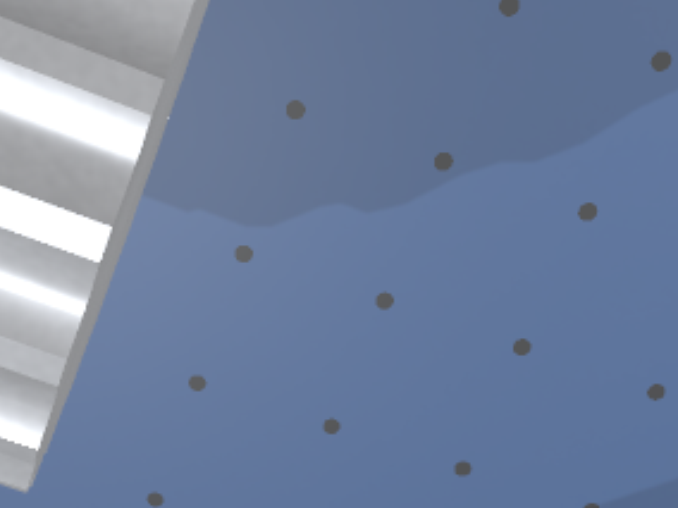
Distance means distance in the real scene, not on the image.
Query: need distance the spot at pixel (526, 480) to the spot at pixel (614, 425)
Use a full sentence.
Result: The direct distance between the spot at pixel (526, 480) and the spot at pixel (614, 425) works out to 1.1 cm.
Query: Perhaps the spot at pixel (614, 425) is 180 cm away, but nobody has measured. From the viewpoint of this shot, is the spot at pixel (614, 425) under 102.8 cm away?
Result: Yes
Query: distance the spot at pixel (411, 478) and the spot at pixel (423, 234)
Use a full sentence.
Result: Between the spot at pixel (411, 478) and the spot at pixel (423, 234), the distance is 2.7 cm.
